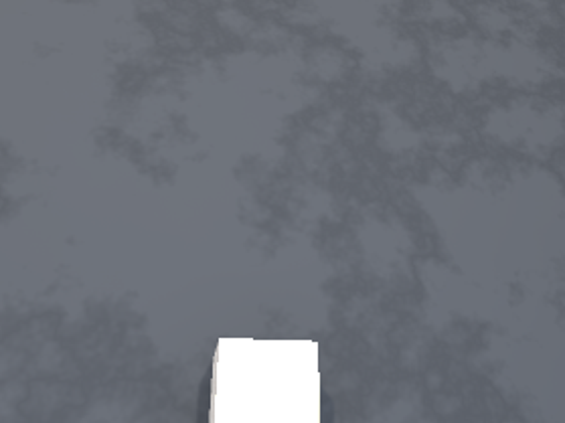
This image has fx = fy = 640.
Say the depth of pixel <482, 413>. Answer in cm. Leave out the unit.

25.2

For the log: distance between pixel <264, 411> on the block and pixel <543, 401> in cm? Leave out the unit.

12.1

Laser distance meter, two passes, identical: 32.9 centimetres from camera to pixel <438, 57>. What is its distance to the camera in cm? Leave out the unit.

32.9

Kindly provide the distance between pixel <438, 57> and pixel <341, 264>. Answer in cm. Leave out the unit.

13.2

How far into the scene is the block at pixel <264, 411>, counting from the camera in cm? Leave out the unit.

21.2

